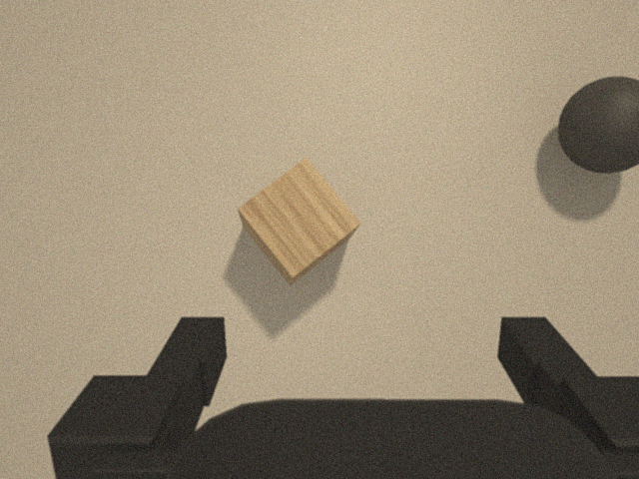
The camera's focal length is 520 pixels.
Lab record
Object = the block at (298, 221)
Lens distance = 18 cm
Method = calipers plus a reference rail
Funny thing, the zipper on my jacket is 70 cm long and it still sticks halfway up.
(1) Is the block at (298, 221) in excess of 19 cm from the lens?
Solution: no
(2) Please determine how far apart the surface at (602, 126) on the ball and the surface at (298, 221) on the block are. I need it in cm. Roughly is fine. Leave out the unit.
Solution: 12
